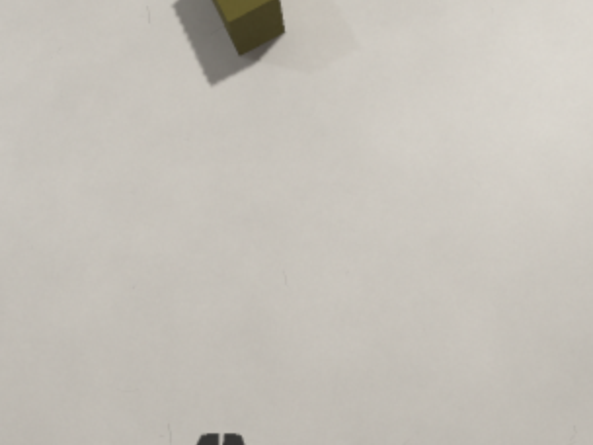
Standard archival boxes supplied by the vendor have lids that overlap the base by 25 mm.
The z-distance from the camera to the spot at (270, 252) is 276 mm.
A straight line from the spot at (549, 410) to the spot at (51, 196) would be 289 mm long.
